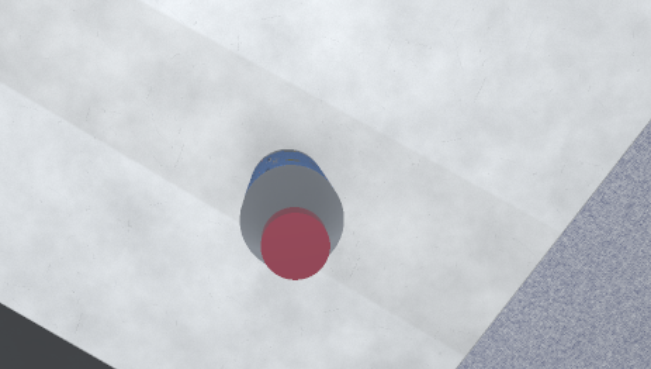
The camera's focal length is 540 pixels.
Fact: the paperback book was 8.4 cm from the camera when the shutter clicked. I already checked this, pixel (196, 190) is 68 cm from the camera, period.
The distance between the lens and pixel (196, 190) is 68 cm.
